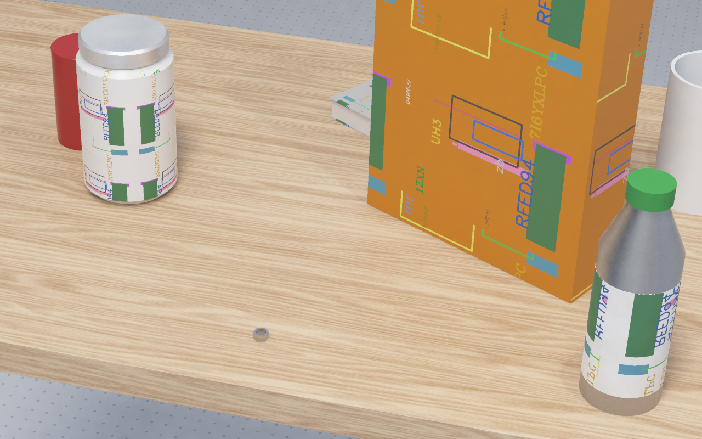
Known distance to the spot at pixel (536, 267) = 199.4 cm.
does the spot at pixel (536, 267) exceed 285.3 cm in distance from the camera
No

